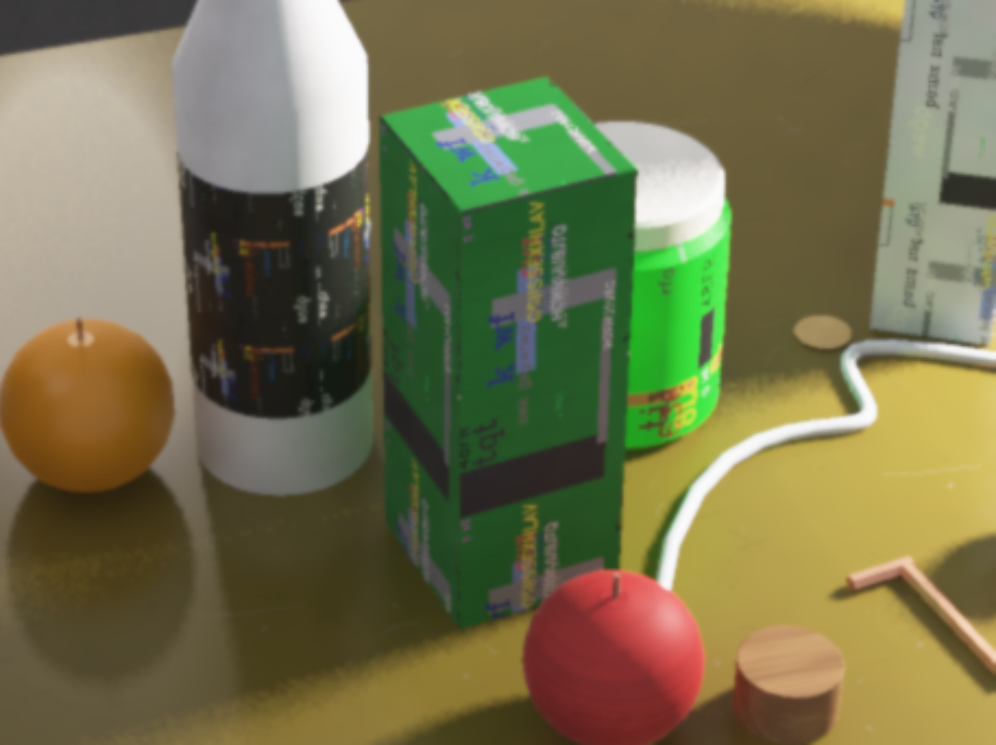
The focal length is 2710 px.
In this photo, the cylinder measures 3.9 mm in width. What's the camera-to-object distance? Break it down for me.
3.9 mm can't be right, so I'll go by the picture.
True size ≈ 3.9 cm
Edge pixels: (734, 680), (841, 689)
Apparent size = √((841 − 734)² + (689 − 680)²) = 107 px
Depth = focal length × true size / apparent size = 2710 × 3.9 / 107 = 98.8 cm
